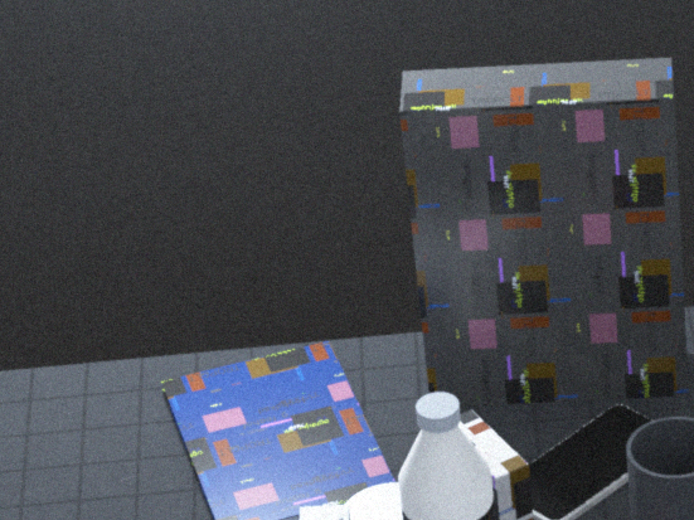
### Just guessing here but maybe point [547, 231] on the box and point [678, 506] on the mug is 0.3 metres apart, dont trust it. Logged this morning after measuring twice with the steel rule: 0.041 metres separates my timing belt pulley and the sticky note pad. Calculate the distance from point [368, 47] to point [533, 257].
0.43 metres.

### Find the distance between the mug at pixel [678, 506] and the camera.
2.49 metres.

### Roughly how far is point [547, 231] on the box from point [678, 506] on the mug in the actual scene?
0.27 metres.

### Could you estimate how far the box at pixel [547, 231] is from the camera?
2.64 metres.

